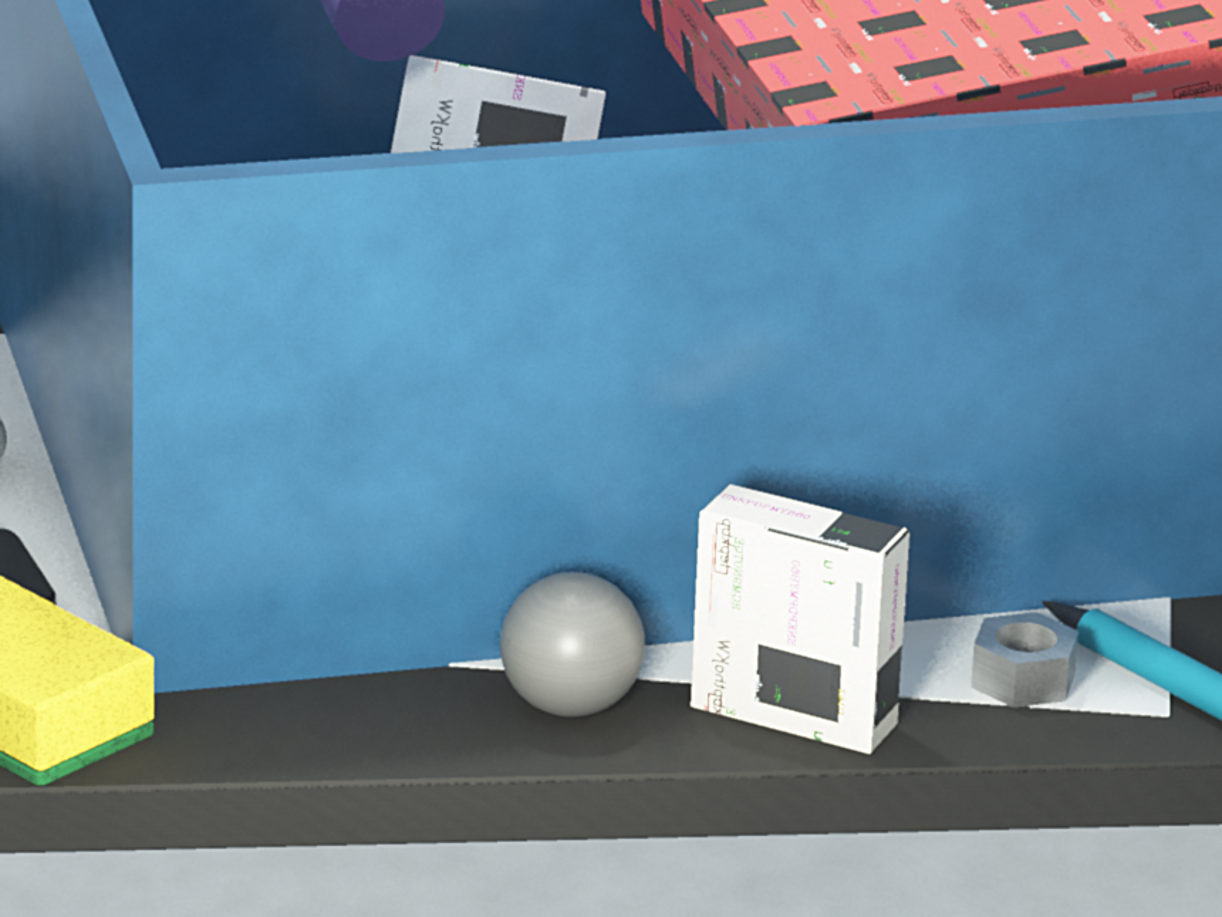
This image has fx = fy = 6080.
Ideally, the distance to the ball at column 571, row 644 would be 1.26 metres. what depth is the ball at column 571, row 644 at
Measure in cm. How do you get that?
Actual size ≈ 5.6 cm
Edges: (521, 695), (623, 594)
Size in pixels = √((623 - 521)² + (695 - 594)²) = 144 px
Distance from the camera = focal length · actual size / size in pixels = 6080 · 5.6 / 144 = 236.4 cm
